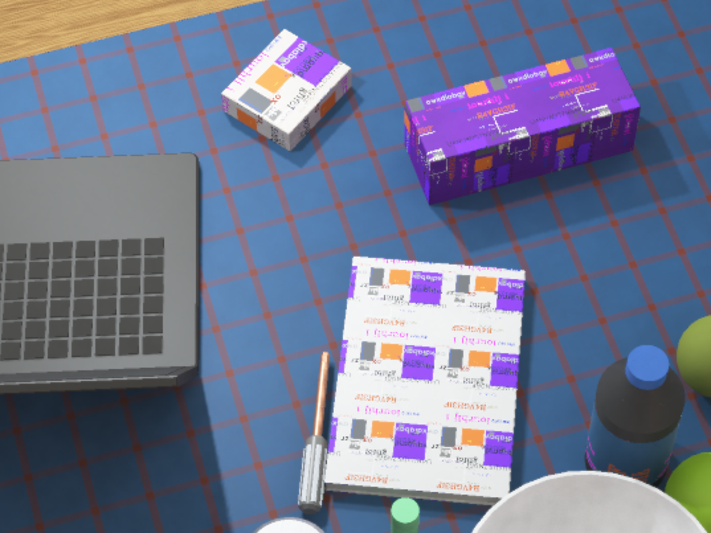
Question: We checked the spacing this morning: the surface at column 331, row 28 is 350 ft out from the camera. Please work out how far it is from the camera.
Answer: About 5.8 ft, going by the photo. Is 350 ft a typo?

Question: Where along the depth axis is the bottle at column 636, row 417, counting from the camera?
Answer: 4.6 ft

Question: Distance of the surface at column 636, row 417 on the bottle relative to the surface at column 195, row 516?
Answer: 1.2 ft

